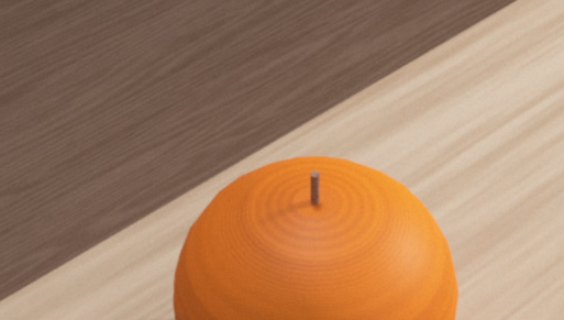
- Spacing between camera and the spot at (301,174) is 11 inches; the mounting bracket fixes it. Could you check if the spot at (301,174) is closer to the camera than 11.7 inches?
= yes
